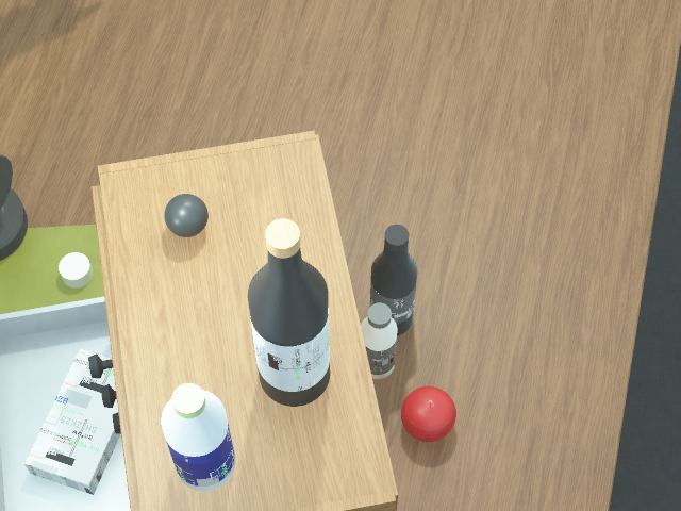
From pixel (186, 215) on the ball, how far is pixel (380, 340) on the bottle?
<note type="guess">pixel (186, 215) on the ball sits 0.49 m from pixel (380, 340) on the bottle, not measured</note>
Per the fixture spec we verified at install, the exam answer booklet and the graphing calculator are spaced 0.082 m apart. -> Approximately 0.36 m.
